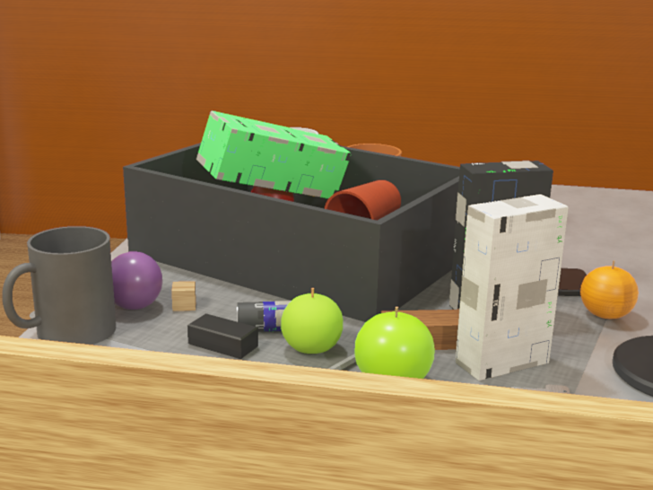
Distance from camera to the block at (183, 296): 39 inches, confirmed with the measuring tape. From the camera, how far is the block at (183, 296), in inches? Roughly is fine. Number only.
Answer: 39
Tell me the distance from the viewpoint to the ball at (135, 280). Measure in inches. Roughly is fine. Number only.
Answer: 38
